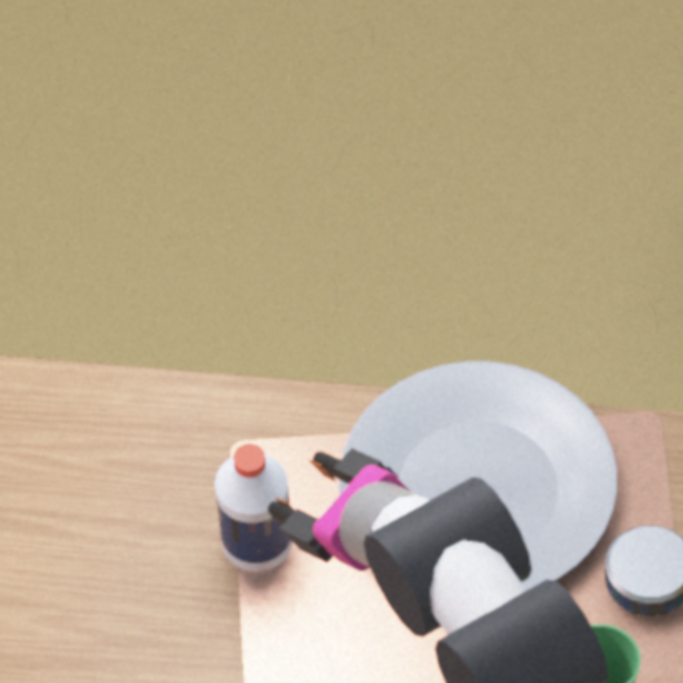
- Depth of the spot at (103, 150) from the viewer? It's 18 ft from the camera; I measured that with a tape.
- Using the given value, 18 ft.
